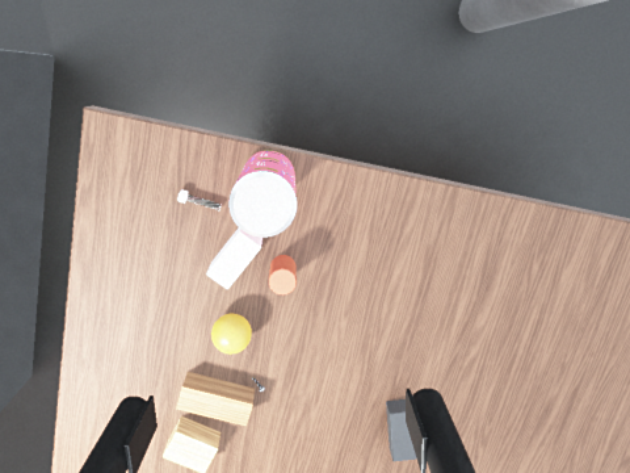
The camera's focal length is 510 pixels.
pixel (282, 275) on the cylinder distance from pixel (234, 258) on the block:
0.052 metres
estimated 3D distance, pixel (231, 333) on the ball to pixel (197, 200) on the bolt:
0.142 metres
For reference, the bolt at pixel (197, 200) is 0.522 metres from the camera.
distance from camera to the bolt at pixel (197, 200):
0.522 metres
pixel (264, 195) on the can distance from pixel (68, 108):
0.957 metres
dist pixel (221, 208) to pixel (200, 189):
0.029 metres
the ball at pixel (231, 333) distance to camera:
0.532 metres
